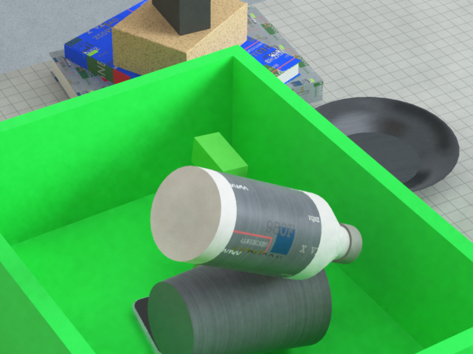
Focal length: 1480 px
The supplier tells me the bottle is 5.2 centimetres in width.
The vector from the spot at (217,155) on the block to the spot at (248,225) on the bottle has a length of 18.9 centimetres.
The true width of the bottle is 5.2 centimetres.
